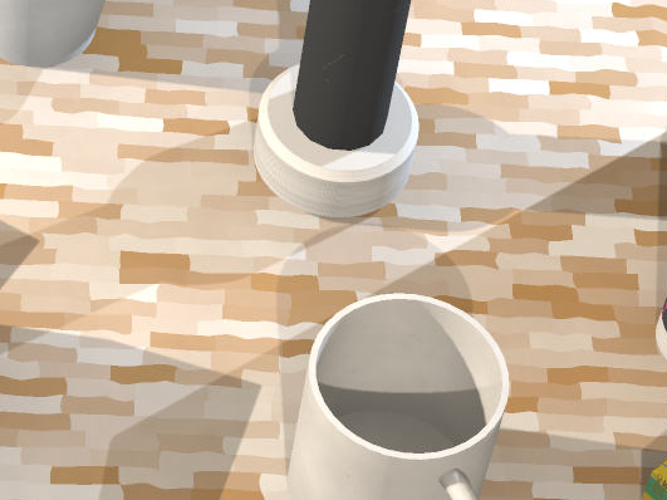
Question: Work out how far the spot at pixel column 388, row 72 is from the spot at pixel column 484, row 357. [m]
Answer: around 0.161 meters

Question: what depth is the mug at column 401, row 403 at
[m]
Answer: around 1.251 meters

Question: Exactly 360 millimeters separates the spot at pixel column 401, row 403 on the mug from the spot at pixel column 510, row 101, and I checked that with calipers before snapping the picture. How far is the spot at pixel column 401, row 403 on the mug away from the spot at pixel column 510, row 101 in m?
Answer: 0.36 meters

